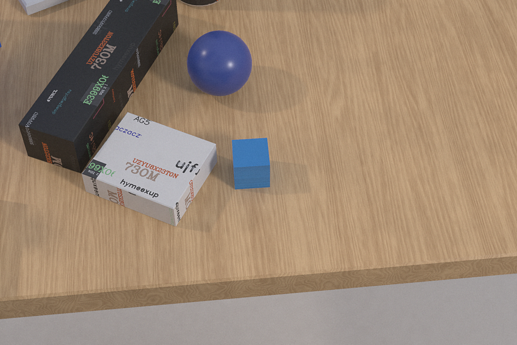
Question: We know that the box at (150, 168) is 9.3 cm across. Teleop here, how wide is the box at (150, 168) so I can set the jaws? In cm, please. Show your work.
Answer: Real size: about 9.3 cm (given)
Answer: 9.3 cm
